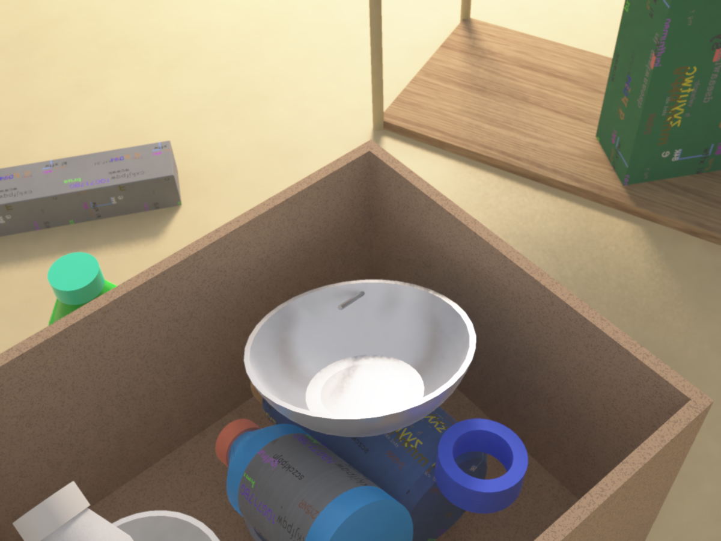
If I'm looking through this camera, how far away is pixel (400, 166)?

~551 mm.

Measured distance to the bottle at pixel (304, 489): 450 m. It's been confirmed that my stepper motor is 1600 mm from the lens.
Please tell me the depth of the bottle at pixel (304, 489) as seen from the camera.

It looks closer to 451 mm, so I'd double-check that 450 m.

